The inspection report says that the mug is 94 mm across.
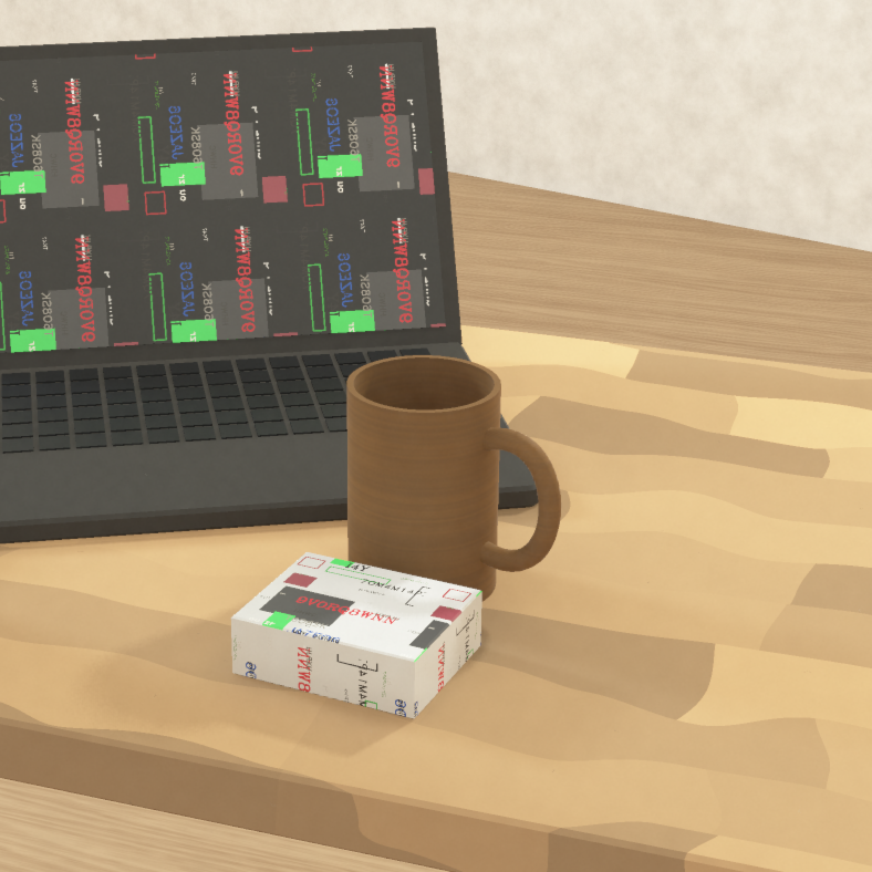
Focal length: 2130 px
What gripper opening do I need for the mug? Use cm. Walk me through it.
Physical span = 9.4 cm (from the question)
Answer: 9.4 cm
